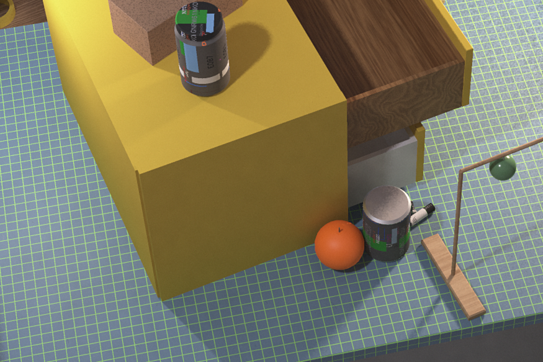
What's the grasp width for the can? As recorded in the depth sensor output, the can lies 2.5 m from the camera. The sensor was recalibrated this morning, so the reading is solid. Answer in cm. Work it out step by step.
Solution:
Depth ≈ 250.0 cm (given)
Endpoints: (363, 223), (409, 223)
Span in pixels = 409 − 363 = 46 px
Focal length ≈ 1610 px
True span = depth × span in pixels / focal length = 250.0 × 46 / 1610 = 7.1 cm
